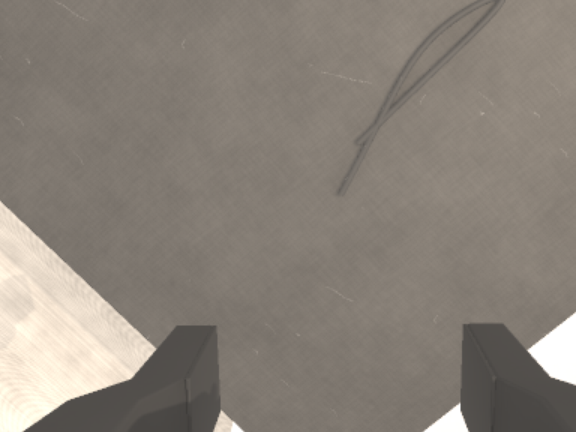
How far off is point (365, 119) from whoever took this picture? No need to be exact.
41 cm.

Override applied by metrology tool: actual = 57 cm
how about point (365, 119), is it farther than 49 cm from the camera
Yes.

